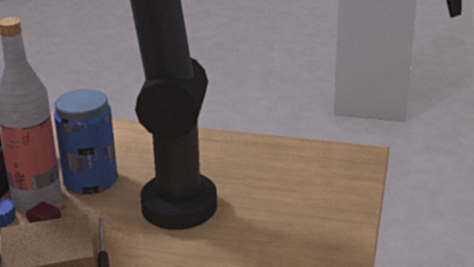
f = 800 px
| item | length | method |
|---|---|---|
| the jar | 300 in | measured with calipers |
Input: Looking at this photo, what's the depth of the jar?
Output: 48.3 in
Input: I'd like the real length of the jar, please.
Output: That 300 in doesn't fit this picture. I'd estimate 6.5 in.
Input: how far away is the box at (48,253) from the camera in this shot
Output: 42.6 in
